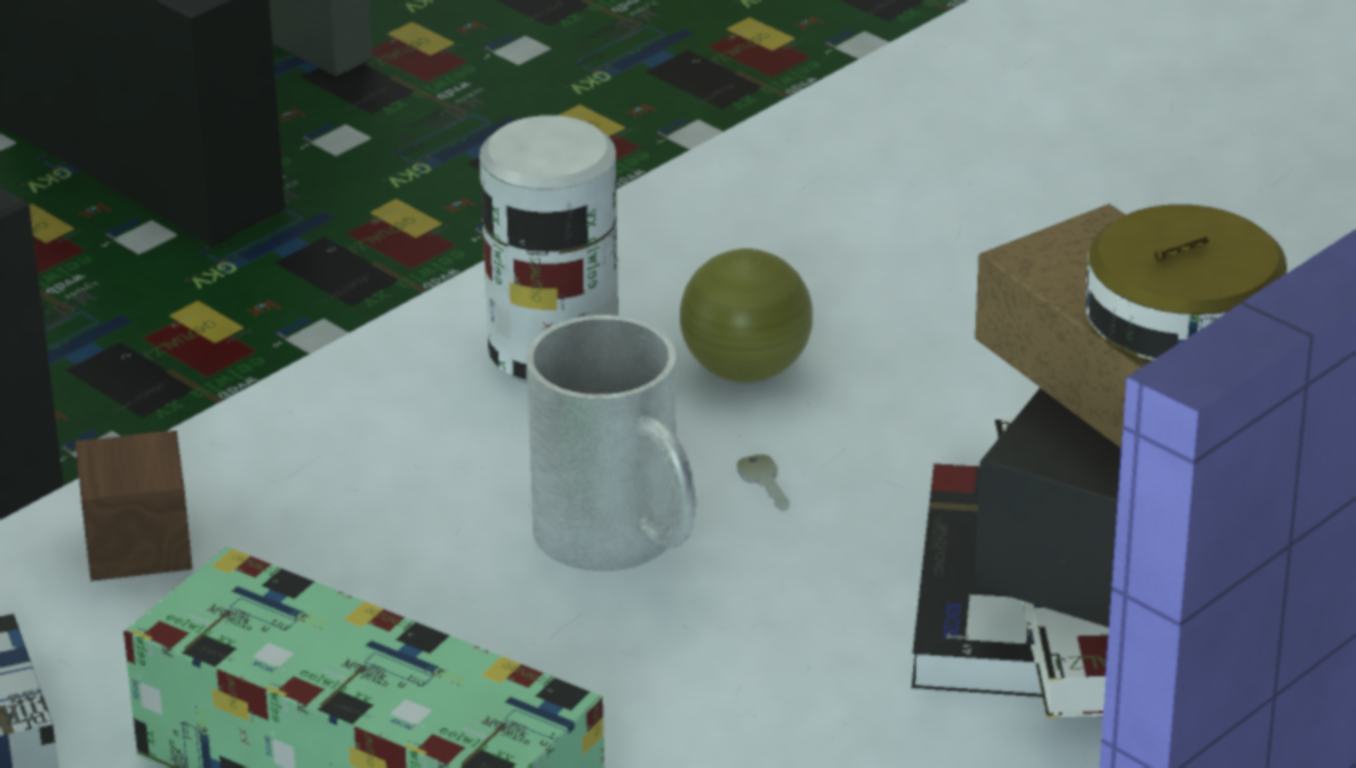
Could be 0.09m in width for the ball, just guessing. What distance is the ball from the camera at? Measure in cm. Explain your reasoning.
Physical span ≈ 6.5 cm
Edge pixels: (680, 315), (813, 315)
Span in the image = 813 − 680 = 133 px
Focal length ≈ 3820 px
Depth = focal length × physical span / span in the image = 3820 × 6.5 / 133 = 186.7 cm
